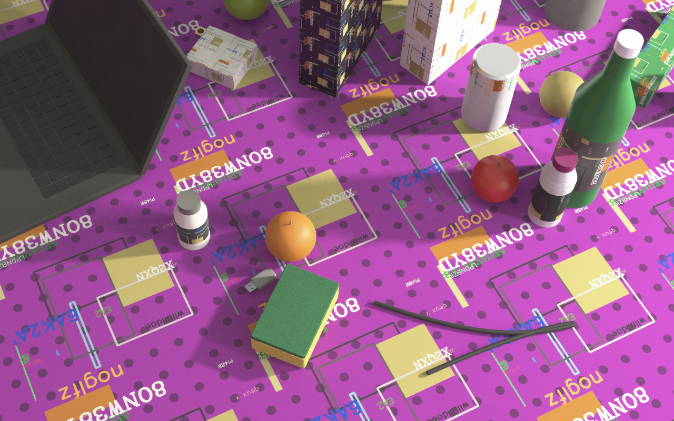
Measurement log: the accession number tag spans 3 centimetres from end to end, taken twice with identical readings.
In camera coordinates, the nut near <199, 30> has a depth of 156 centimetres.
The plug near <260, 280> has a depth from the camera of 133 centimetres.
